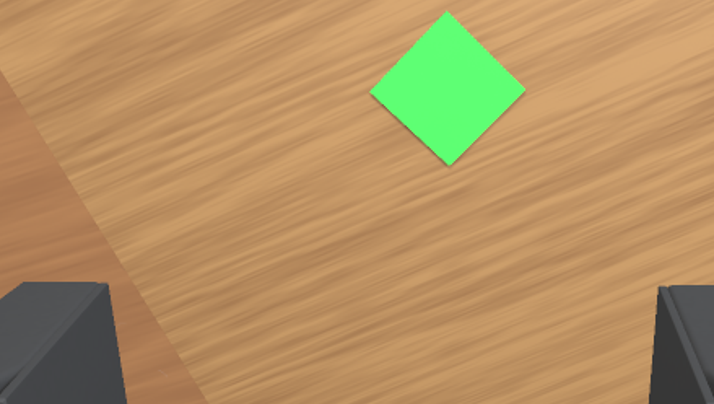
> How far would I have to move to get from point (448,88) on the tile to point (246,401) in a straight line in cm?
17.4 centimetres
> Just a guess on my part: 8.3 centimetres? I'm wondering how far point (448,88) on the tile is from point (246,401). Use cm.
17.4 centimetres
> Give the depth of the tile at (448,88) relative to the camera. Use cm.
38.7 centimetres
